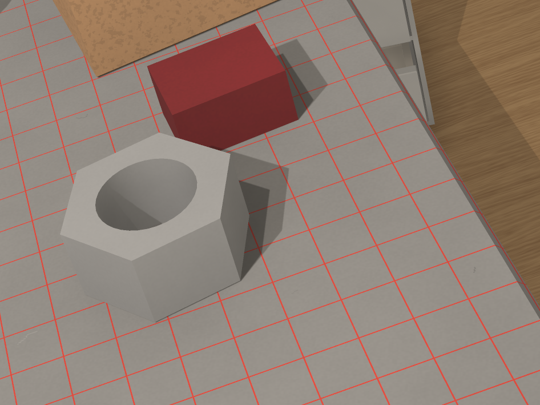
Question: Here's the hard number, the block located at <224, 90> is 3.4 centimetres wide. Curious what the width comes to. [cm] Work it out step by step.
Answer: Actual size = 3.4 cm, as given
So the width is 3.4 cm.
